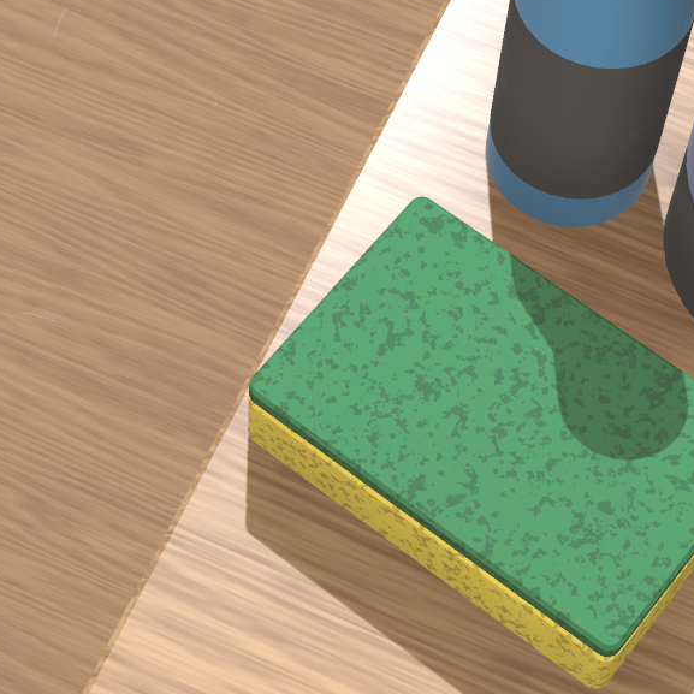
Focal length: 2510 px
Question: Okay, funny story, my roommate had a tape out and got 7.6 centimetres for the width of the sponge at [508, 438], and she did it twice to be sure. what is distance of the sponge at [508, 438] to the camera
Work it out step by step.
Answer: Real size: about 7.6 cm, as given
Edges: (412, 557), (594, 310)
Size in the image = sqrt((594 - 412)^2 + (557 - 310)^2) = 307 px
Depth = focal length * real size / size in the image = 2510 * 7.6 / 307 = 62.1 cm
